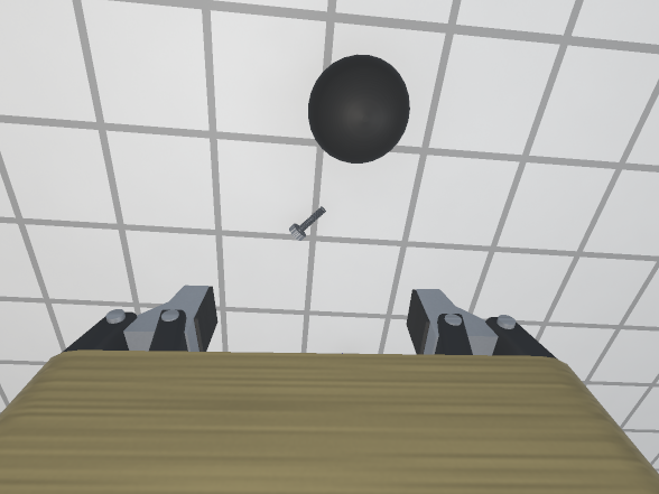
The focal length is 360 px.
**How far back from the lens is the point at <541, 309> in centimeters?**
I'd estimate 23.7 cm.

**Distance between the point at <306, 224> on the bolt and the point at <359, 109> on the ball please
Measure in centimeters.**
Approximately 7.4 cm.

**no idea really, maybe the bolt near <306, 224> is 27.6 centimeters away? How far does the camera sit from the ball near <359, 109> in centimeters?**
Looks like 13.3 cm.

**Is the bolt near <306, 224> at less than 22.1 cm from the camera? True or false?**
true

